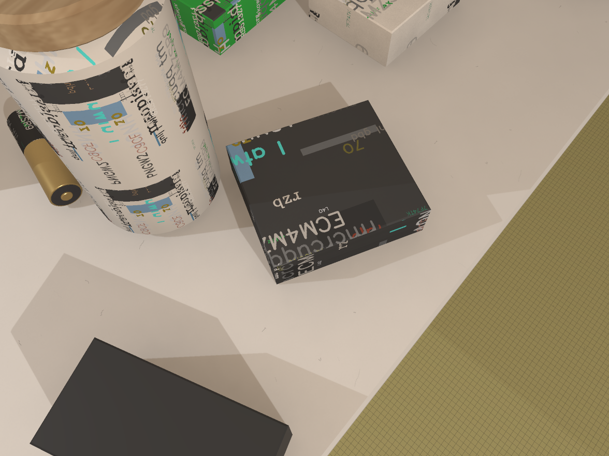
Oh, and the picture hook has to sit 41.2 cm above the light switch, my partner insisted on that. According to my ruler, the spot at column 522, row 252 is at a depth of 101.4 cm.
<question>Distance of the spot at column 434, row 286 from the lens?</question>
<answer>about 27.3 cm</answer>
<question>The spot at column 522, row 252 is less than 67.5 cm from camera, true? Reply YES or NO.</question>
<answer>NO</answer>
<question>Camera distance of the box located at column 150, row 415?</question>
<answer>about 20.4 cm</answer>
